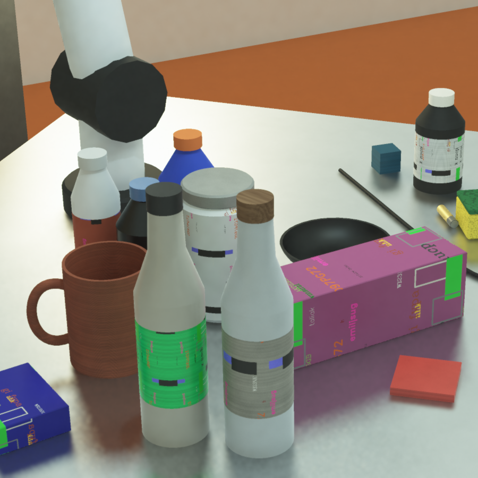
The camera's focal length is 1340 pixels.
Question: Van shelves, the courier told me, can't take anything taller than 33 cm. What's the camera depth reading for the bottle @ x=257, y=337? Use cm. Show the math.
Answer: Physical span ≈ 5.9 cm
Edge pixels: (221, 324), (293, 322)
Span in the image = sqrt((293 - 221)^2 + (324 - 322)^2) = 72 px
Depth = focal length * physical span / span in the image = 1340 * 5.9 / 72 = 109.8 cm
